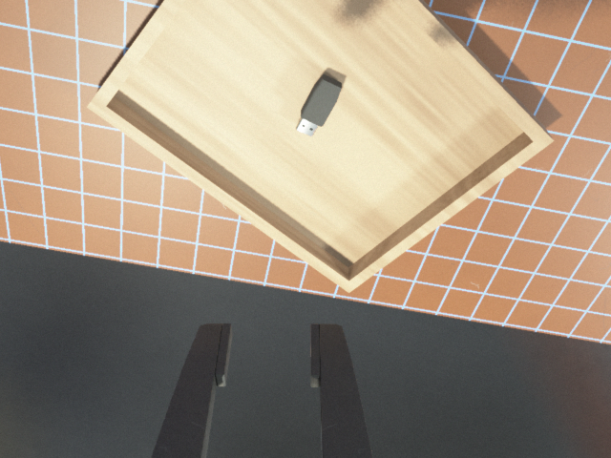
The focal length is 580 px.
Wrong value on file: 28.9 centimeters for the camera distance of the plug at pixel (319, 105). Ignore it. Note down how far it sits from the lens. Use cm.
Approximately 23.5 centimeters.
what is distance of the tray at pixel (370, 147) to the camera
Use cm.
Approximately 25.5 centimeters.
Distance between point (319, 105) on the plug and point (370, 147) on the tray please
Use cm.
Approximately 3.3 centimeters.
